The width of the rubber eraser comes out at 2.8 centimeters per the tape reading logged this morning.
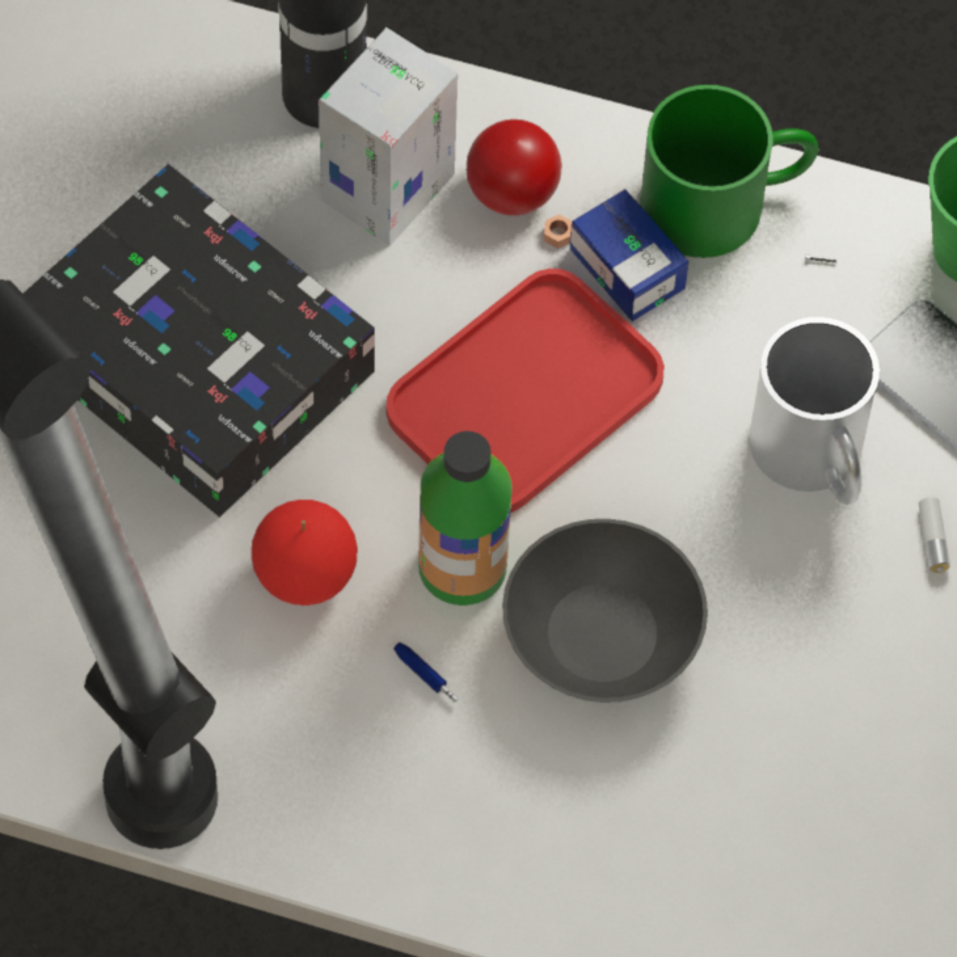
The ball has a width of 7 centimeters.
